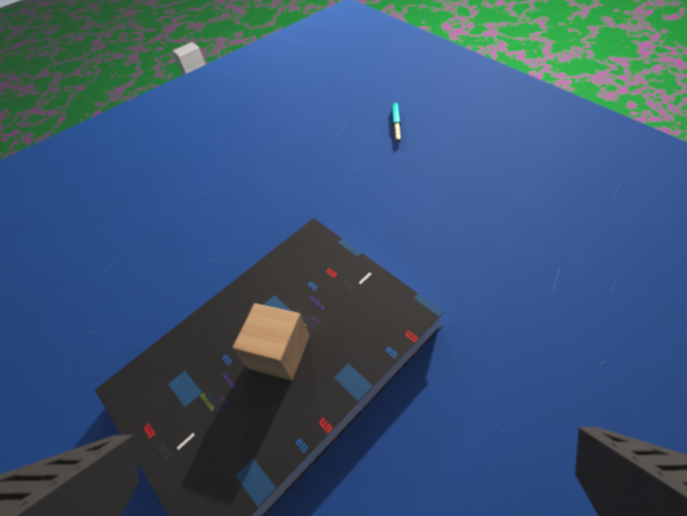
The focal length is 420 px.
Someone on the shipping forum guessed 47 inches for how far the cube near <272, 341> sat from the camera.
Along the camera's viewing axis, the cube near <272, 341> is 11.4 inches out.
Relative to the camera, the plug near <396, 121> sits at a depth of 19.7 inches.
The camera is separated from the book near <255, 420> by 11.6 inches.
